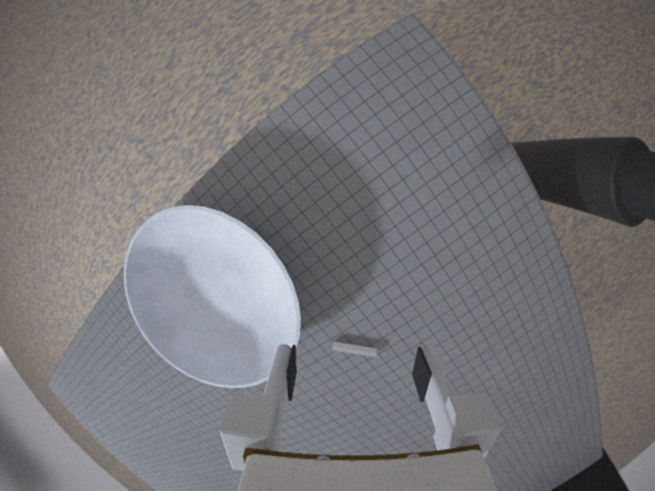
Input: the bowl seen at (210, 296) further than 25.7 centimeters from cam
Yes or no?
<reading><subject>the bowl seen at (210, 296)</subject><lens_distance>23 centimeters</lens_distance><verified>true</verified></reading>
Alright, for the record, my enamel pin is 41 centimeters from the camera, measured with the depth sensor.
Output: no
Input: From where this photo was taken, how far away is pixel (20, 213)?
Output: 122.1 centimeters
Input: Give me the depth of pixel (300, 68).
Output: 90.5 centimeters
